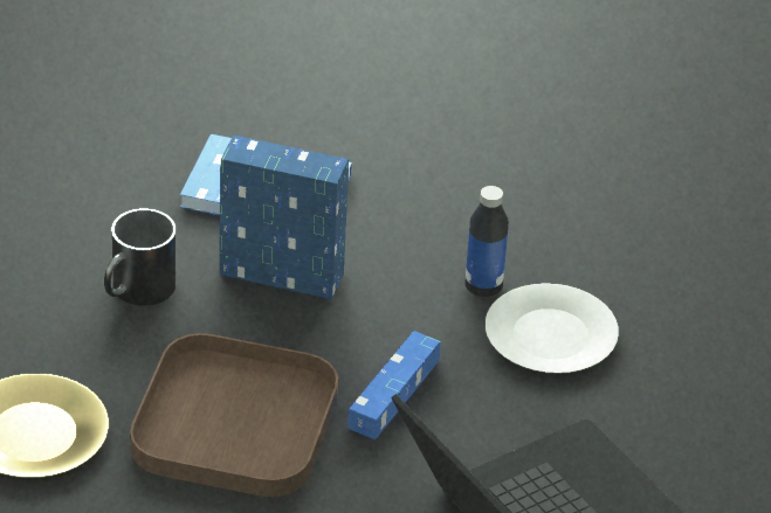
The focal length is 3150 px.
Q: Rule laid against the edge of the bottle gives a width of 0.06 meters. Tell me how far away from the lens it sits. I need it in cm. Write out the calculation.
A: Actual size ≈ 6.0 cm (as stated)
Edge pixels: (468, 239), (505, 242)
Size in pixels = √((505 − 468)² + (242 − 239)²) = 37 px
Depth = focal length × actual size / size in pixels = 3150 × 6.0 / 37 = 510.8 cm
